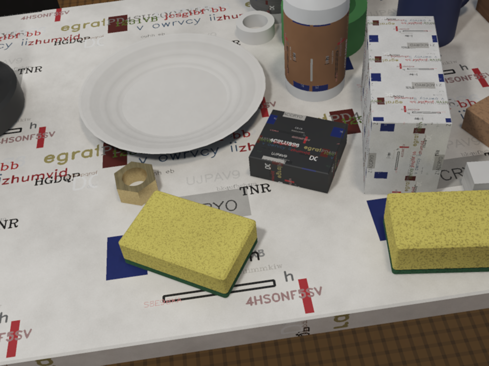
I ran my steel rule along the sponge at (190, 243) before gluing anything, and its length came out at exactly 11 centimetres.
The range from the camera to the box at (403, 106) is 55.3 centimetres.
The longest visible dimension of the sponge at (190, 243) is 11 centimetres.
